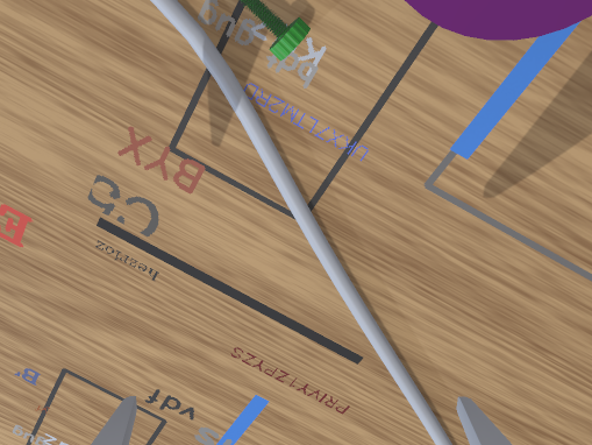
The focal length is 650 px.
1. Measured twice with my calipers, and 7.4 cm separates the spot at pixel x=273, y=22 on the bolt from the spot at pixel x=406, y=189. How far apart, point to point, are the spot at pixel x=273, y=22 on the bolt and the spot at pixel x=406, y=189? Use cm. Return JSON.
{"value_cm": 7.4}
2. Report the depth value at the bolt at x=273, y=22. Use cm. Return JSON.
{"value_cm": 19.5}
